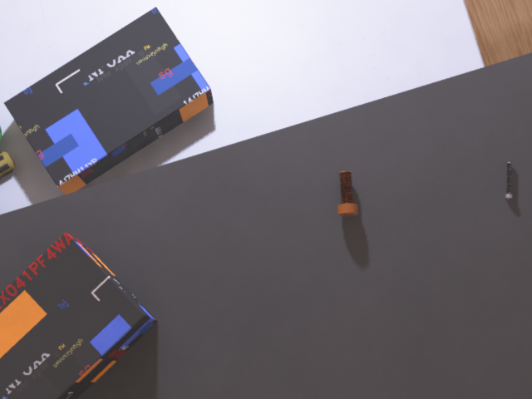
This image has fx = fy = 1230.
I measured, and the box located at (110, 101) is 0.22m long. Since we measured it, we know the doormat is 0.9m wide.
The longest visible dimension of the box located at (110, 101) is 0.22m.
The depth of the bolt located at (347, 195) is 1.02m.
